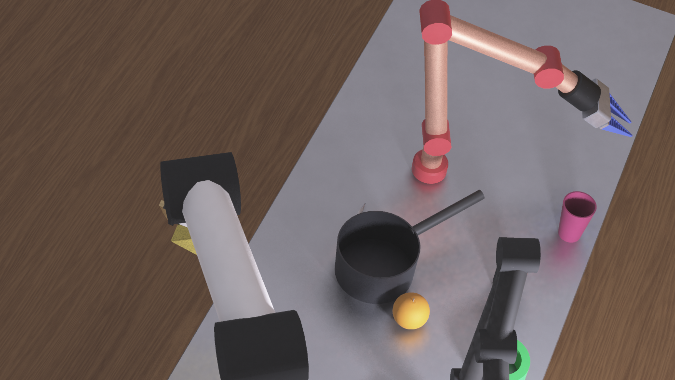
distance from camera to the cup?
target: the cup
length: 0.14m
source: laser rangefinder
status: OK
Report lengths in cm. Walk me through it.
Actual size: about 14.0 cm (from the question)
Opposite edges: (560, 238), (586, 193)
Size in the image = sqrt((586 - 560)^2 + (238 - 193)^2) = 52 px
Focal length: about 1340 px
Depth = focal length * actual size / size in the image = 1340 * 14.0 / 52 = 360.8 cm
